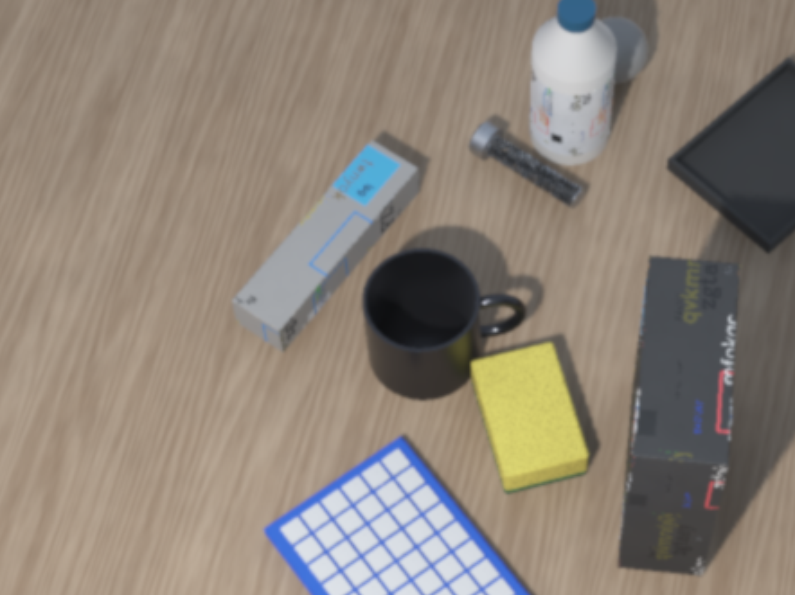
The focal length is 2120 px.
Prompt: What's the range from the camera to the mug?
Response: About 1.7 m.

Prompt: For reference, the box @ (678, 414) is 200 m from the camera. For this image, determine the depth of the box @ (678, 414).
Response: 200 m can't be right. It looks like about 1.4 m.

